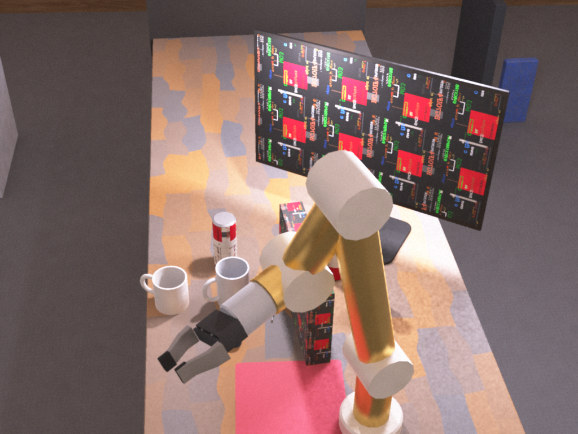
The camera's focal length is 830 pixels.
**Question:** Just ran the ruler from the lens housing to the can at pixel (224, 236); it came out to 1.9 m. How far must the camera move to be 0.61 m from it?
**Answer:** 1.29 m

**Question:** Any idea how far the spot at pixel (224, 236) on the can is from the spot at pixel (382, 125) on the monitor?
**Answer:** 0.44 m

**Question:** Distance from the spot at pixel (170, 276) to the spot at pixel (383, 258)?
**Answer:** 0.51 m

